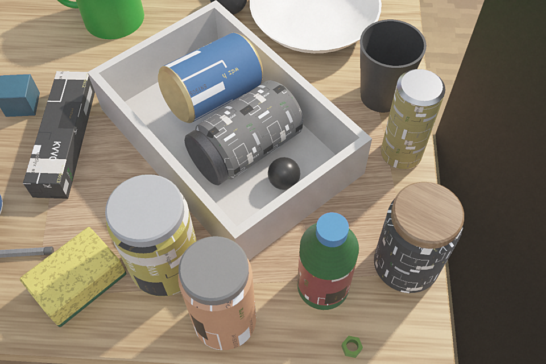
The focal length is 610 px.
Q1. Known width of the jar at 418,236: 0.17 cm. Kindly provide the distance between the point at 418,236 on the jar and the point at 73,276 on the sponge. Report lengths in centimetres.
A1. 36.4 cm

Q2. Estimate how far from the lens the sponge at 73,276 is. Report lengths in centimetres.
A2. 66 cm

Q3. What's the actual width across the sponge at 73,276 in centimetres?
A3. 9.1 cm

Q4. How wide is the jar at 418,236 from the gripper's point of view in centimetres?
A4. About 7.2 cm, going by the photo. Is 0.17 cm a typo?

